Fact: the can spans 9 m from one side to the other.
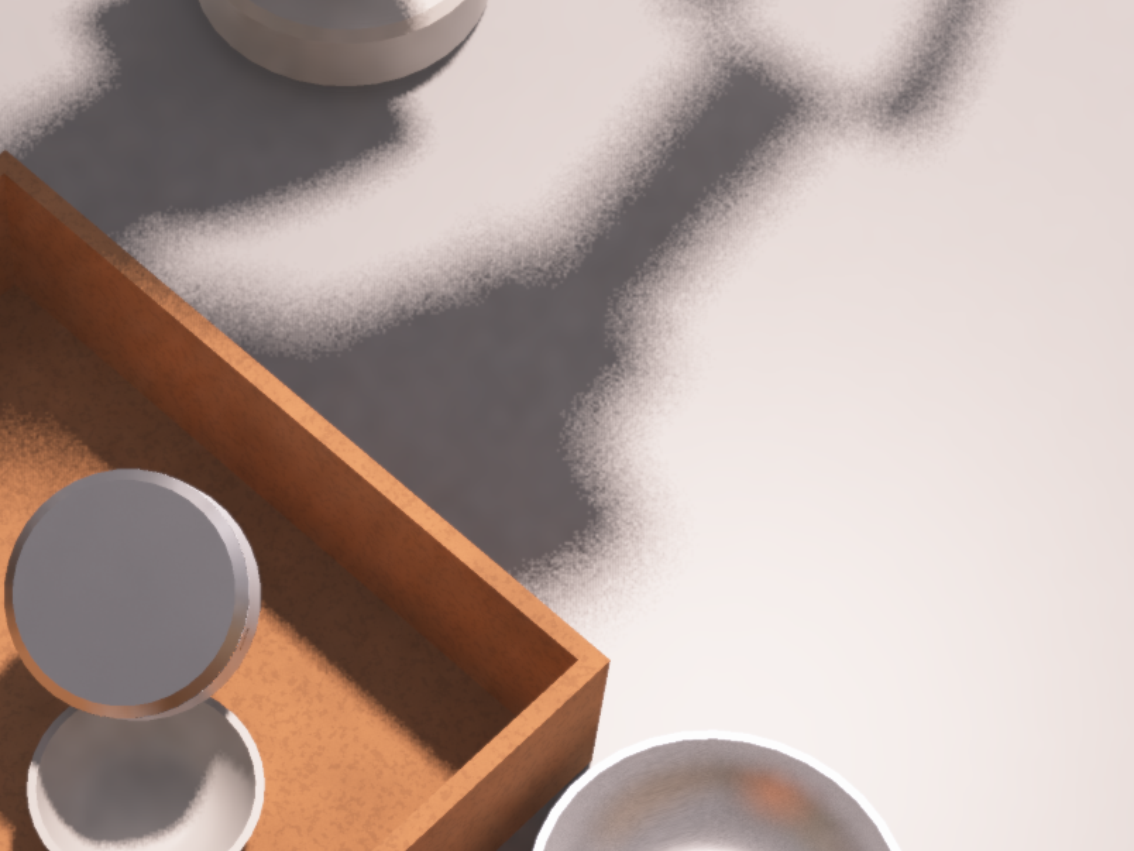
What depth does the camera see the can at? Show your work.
9 m can't be right, so I'll go by the picture.
Real size ≈ 8.7 cm
Edge pixels: (4, 594), (260, 594)
Size in the image = 260 − 4 = 256 px
Focal length ≈ 3550 px
Distance = focal length × real size ÷ size in the image = 3550 × 8.7 ÷ 256 = 120.6 cm
